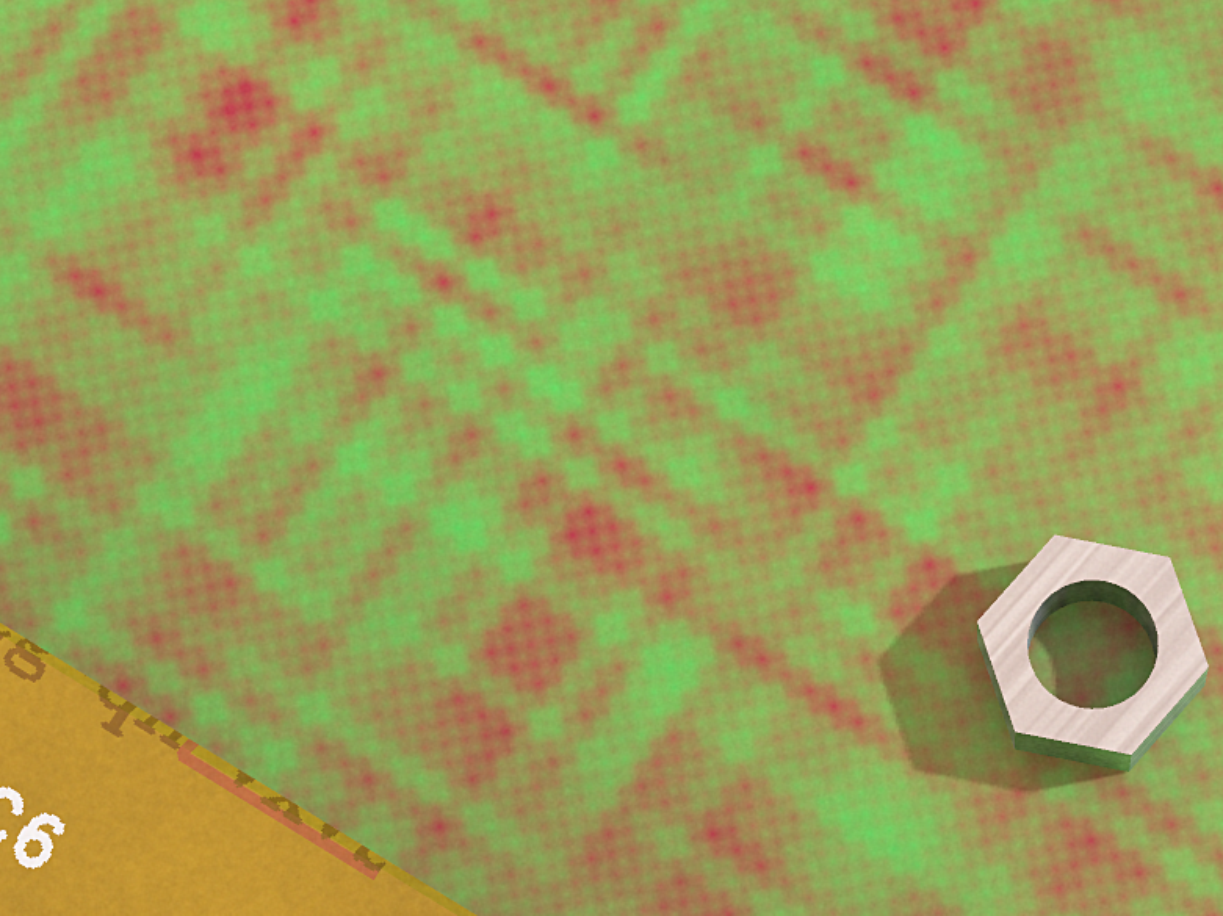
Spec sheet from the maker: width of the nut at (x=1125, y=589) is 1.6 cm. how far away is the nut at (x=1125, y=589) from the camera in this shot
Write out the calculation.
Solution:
Real span = 1.6 cm (your figure)
Endpoints: (977, 631), (1206, 675)
Span in the image = √((1206 - 977)² + (675 - 631)²) = 233 px
Focal length ≈ 5370 px
Depth = focal length · real span / span in the image = 5370 · 1.6 / 233 = 36.9 cm
